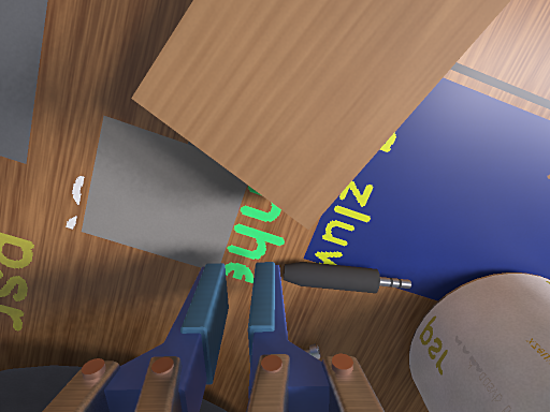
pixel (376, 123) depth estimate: 8.9 centimeters
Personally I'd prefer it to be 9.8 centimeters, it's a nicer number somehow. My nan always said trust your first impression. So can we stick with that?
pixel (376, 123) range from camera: 8.9 centimeters
